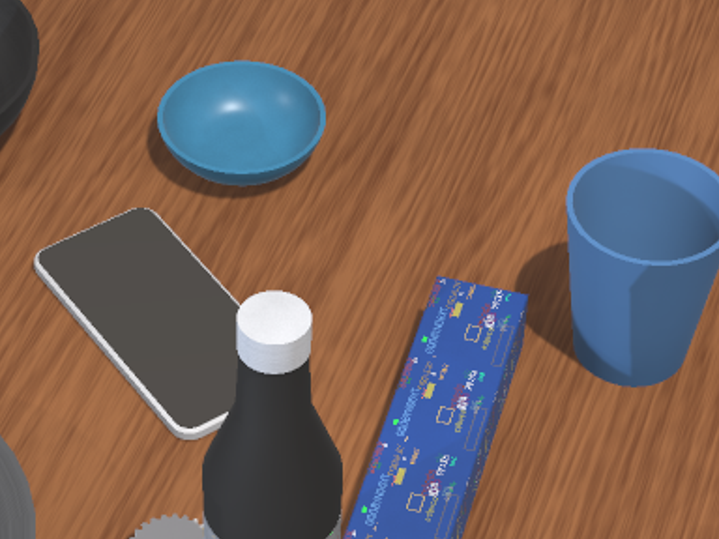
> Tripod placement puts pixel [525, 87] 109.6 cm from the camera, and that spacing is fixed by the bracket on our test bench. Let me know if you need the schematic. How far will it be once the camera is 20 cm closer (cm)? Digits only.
89.6
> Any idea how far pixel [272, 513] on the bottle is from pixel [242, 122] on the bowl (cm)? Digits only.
30.8
